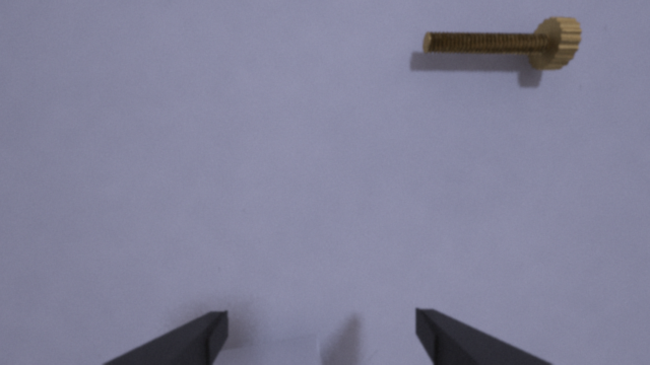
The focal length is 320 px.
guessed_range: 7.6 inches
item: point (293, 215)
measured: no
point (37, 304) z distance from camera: 6.5 inches
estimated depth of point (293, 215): 6.6 inches
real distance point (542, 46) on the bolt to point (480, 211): 3.4 inches
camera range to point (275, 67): 6.5 inches
